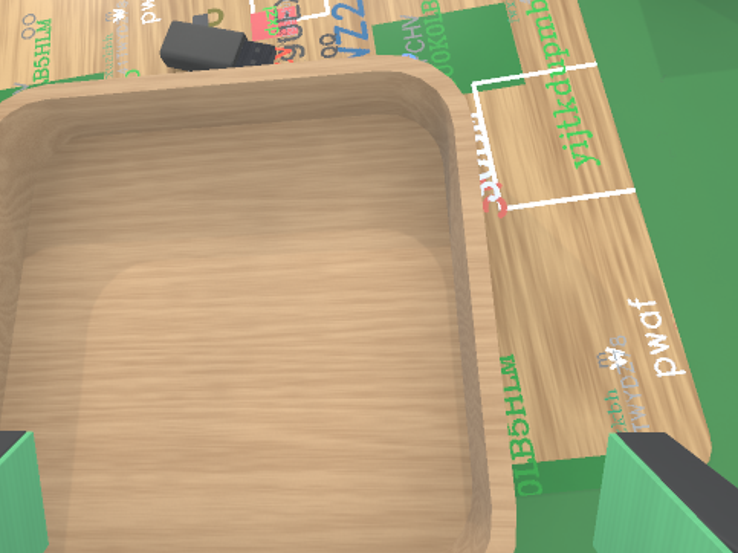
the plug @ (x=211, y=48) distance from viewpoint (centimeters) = 16.9
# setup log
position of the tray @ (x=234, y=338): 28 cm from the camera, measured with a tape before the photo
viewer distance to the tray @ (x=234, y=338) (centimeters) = 28
